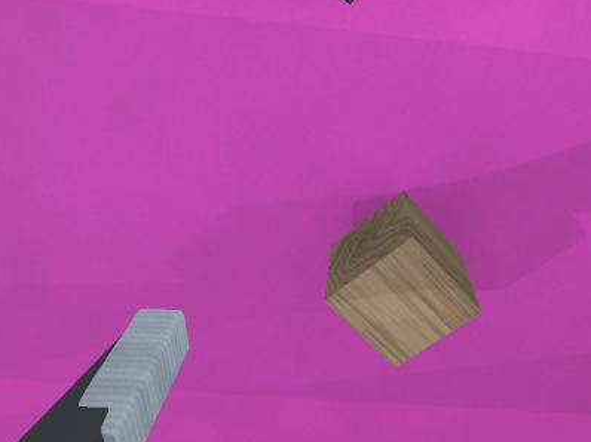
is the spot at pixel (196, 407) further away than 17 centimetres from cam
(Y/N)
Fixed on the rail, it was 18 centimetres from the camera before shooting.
Y
